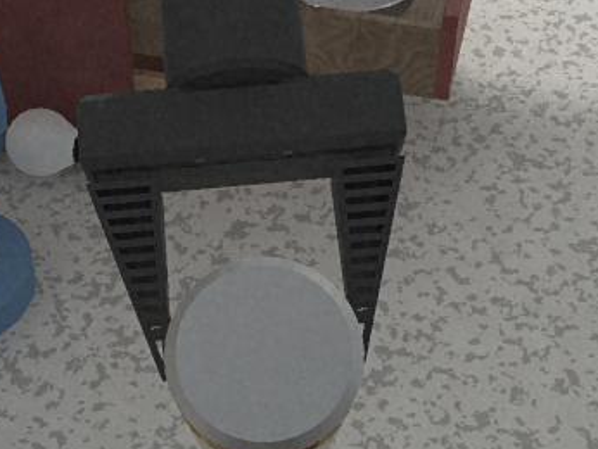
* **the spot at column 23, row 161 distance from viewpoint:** 1.019 m
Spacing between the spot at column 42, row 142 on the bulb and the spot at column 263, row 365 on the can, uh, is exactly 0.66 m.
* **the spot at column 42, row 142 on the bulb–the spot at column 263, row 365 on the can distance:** 0.66 m
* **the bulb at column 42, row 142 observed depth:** 1.018 m
